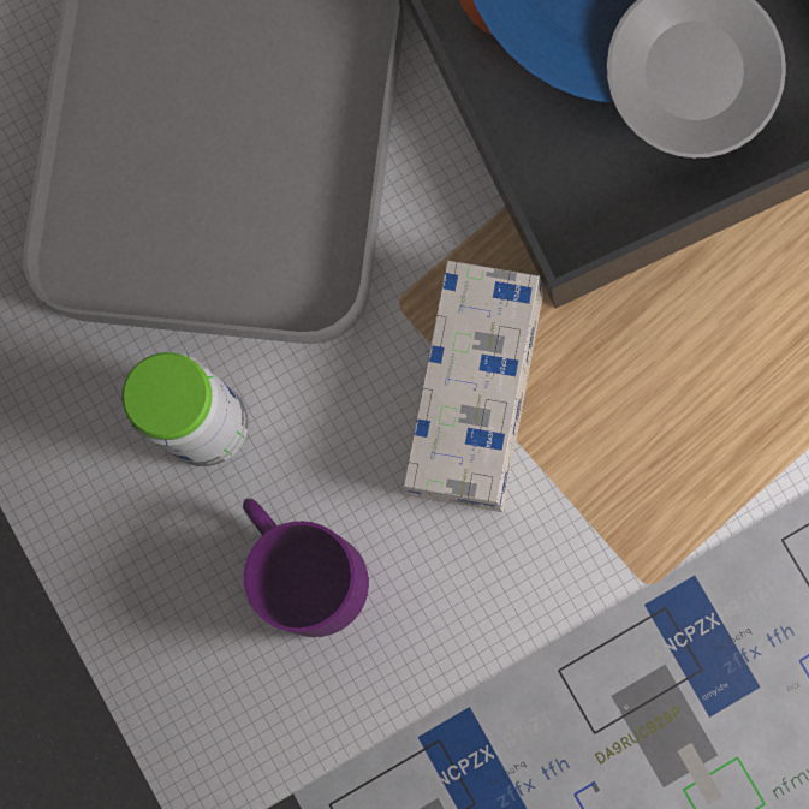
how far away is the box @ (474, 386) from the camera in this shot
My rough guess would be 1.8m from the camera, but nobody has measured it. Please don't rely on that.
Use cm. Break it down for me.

Physical size ≈ 18.3 cm
Edges: (452, 503), (495, 270)
Size in pixels = √((495 - 452)² + (503 - 270)²) = 237 px
Focal length ≈ 2090 px
Depth = focal length × physical size / size in pixels = 2090 × 18.3 / 237 = 161.4 cm
